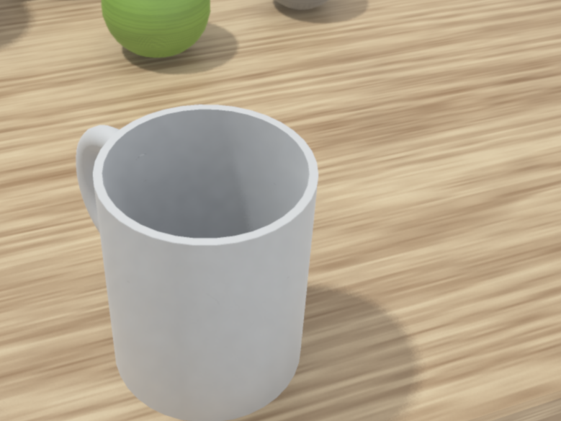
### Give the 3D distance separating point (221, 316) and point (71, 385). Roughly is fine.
around 3 inches

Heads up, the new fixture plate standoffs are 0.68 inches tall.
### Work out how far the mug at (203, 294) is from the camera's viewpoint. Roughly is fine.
around 11 inches

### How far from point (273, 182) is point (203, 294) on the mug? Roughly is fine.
around 3 inches

